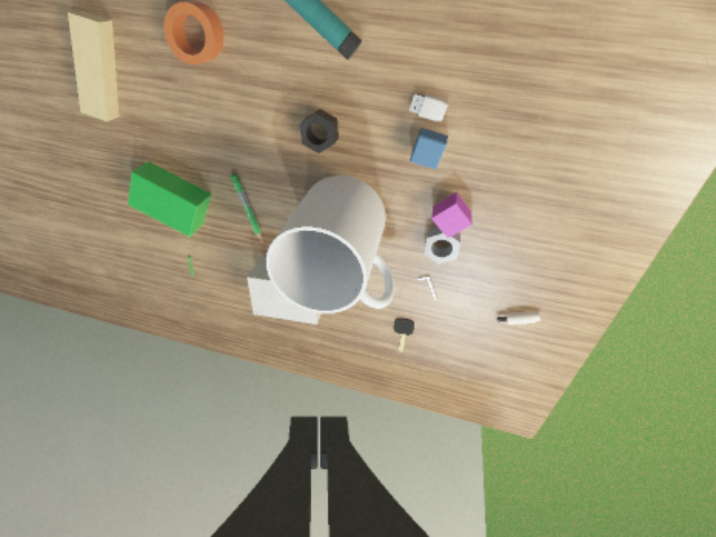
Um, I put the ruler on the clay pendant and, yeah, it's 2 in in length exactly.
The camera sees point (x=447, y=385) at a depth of 22 in.
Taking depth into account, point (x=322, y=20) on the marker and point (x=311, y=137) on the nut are 4 in apart.
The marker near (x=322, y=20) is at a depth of 13 in.
